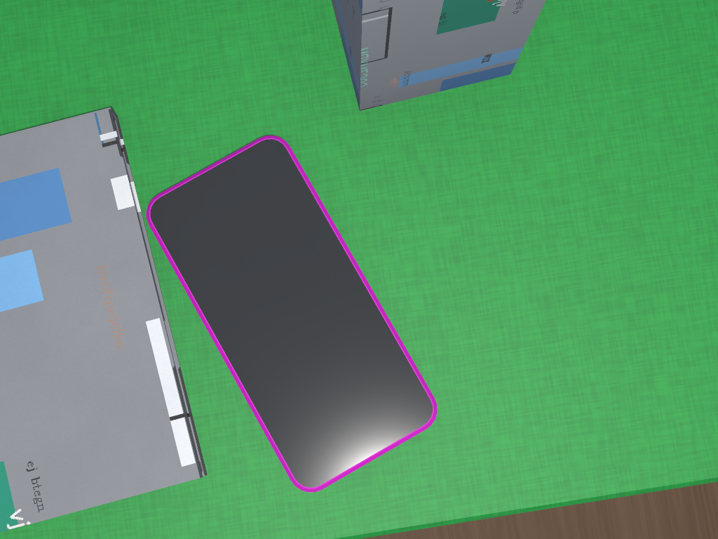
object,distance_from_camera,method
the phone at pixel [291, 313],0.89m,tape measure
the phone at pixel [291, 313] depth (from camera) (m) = 0.89
